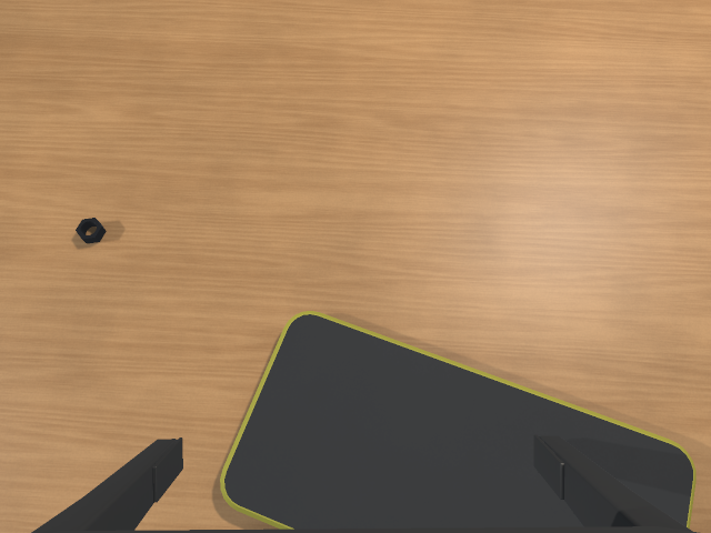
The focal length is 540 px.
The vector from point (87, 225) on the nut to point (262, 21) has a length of 13.7 centimeters.
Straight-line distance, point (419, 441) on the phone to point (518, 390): 4.2 centimeters.
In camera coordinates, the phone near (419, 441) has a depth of 19.8 centimeters.
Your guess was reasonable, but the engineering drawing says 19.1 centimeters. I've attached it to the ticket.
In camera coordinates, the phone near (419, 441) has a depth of 19.1 centimeters.
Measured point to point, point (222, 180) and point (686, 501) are 21.4 centimeters apart.
